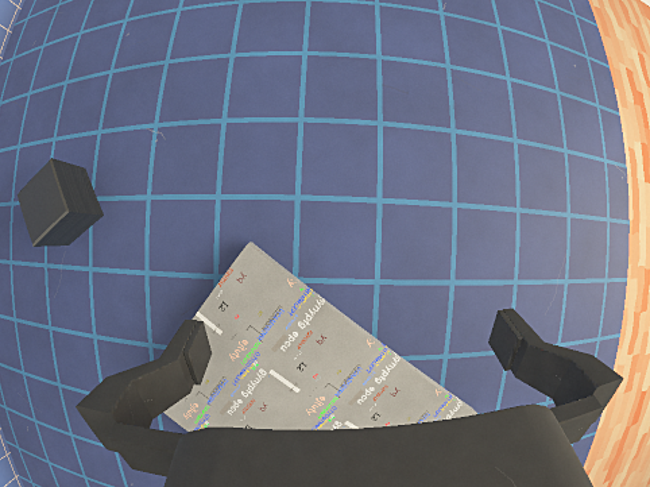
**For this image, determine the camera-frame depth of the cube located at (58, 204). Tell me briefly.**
The depth is 0.157 meters.

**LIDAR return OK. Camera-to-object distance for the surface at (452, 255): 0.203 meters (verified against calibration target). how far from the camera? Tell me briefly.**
0.203 meters, going by the figure you gave.

